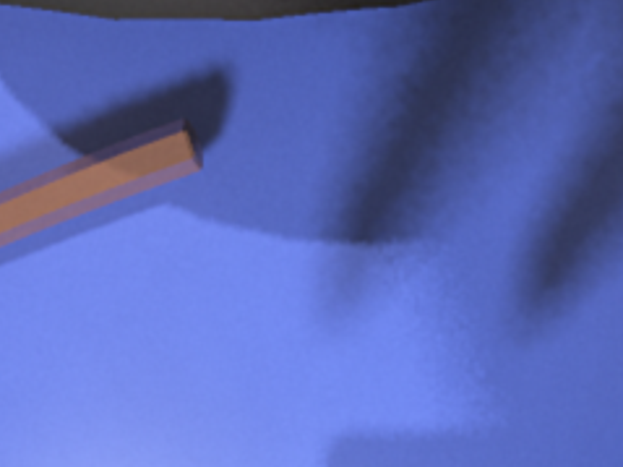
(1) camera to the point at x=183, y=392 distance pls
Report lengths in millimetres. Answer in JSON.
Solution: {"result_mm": 103}
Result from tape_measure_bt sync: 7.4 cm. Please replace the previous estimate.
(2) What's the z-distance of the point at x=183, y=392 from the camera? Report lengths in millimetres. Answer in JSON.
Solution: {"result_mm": 74}
